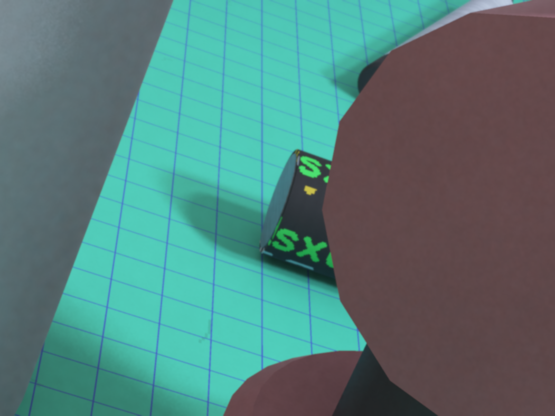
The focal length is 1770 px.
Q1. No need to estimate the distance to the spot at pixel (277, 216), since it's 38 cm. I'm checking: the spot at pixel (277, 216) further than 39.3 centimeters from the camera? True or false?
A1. false

